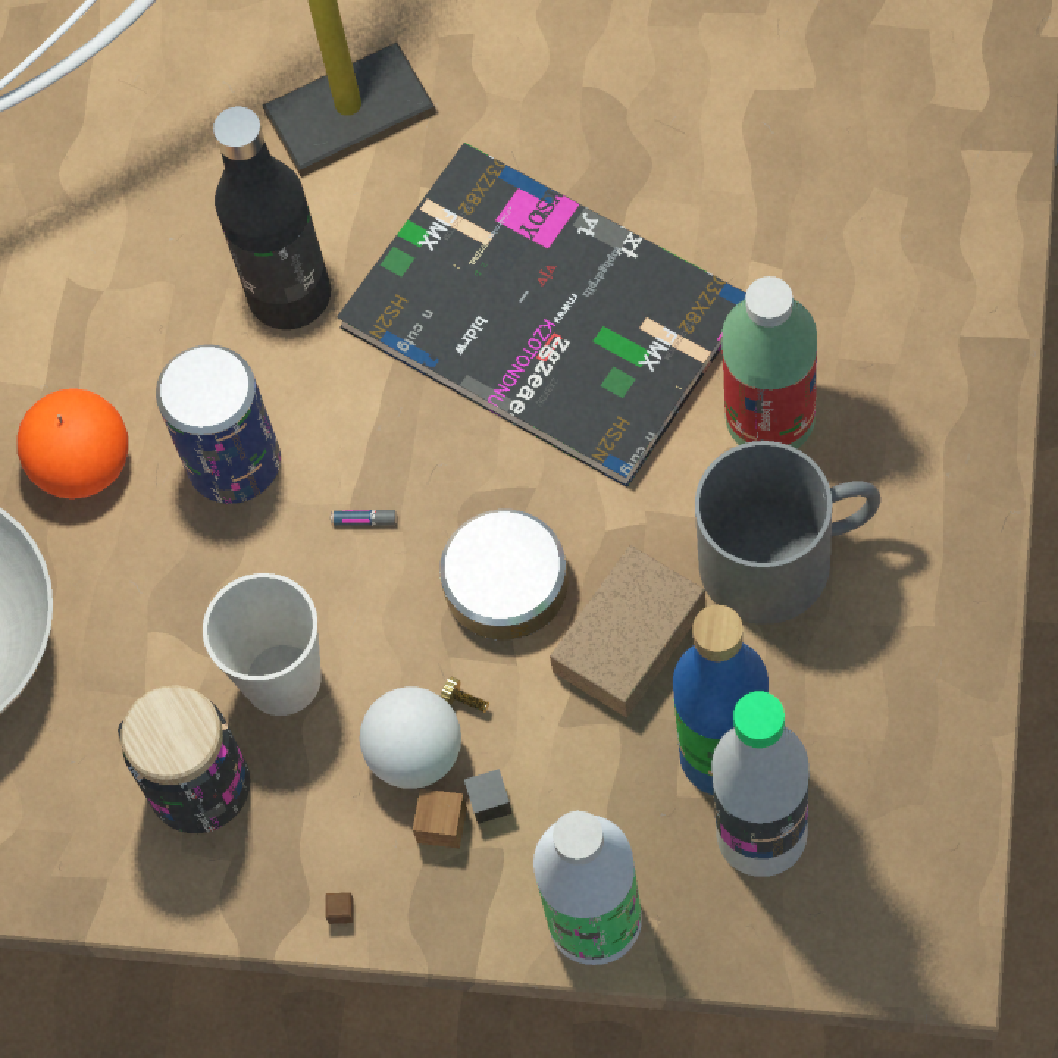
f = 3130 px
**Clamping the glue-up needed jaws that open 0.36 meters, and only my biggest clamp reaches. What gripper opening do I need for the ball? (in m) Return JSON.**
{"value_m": 0.06}

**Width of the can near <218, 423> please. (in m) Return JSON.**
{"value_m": 0.06}

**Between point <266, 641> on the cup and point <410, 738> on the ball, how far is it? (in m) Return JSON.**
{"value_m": 0.15}

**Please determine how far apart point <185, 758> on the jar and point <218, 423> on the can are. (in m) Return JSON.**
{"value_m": 0.23}

